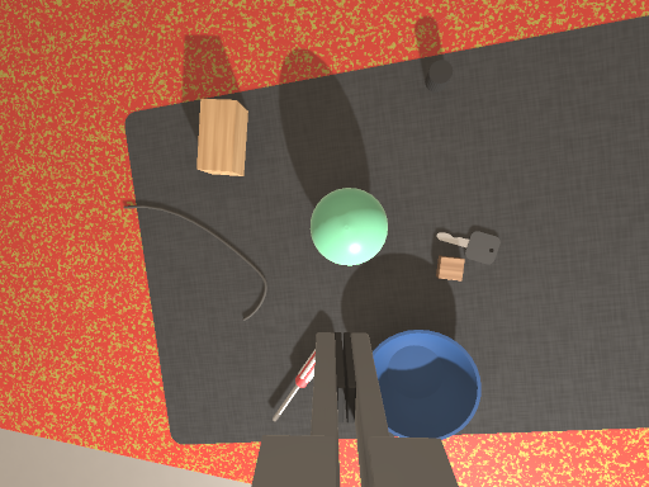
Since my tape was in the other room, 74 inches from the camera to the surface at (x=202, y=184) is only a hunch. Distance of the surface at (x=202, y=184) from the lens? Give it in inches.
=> about 13.3 inches
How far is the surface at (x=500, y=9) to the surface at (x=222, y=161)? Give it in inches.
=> about 11.3 inches
